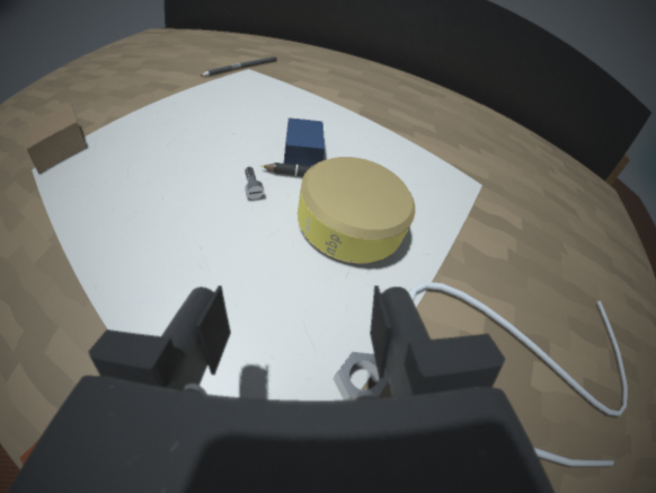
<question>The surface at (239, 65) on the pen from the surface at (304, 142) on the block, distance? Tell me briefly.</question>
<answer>About 10.8 inches, straight-line.</answer>
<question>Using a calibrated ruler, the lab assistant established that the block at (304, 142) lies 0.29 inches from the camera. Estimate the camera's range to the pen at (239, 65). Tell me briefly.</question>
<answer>16 inches from the camera.</answer>
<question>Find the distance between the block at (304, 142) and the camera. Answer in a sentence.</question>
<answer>It looks closer to 10.2 inches, so I'd double-check that 0.29 inches.</answer>
